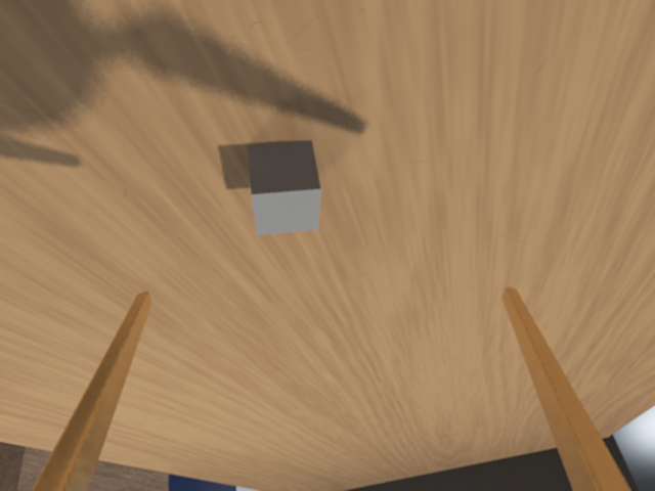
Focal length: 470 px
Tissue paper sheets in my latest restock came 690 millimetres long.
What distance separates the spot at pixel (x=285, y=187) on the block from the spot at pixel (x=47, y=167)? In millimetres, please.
85 millimetres
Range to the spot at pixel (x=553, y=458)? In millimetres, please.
1080 millimetres
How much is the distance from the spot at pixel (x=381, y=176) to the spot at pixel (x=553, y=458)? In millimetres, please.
1140 millimetres
